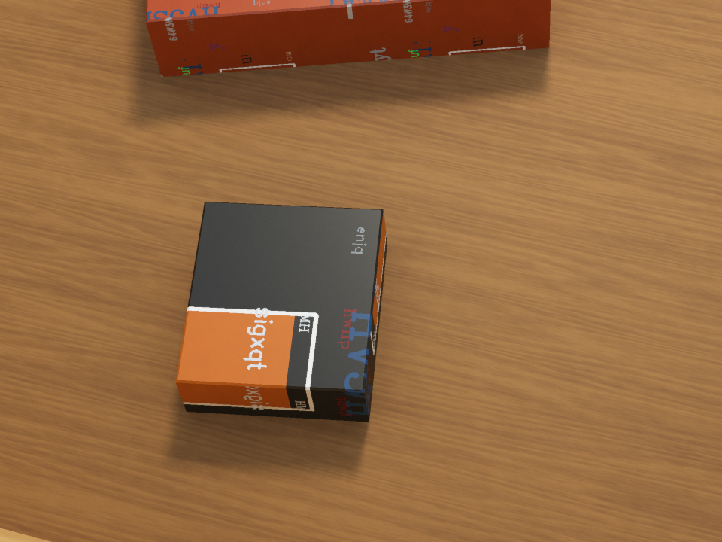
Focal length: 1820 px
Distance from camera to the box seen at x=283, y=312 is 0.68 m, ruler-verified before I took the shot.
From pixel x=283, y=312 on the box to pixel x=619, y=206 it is 0.144 m.
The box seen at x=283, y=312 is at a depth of 0.68 m.
